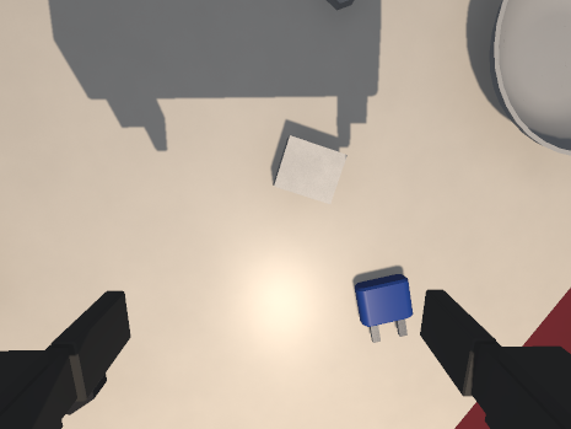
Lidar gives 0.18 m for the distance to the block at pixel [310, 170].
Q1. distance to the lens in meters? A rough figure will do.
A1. 0.18 m

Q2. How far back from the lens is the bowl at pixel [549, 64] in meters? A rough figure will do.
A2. 0.2 m

